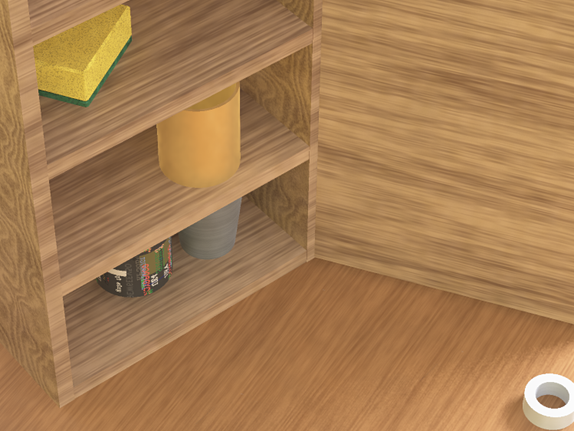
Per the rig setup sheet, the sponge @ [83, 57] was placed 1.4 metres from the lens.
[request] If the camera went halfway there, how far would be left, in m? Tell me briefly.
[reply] That comes to 0.7 metres.
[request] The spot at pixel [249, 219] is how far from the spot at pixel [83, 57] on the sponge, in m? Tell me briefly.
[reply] It comes to 0.4 metres.
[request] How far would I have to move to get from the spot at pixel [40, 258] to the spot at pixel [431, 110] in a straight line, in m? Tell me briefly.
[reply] It comes to 0.4 metres.
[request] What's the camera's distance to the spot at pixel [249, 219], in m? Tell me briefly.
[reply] 1.7 metres from the camera.
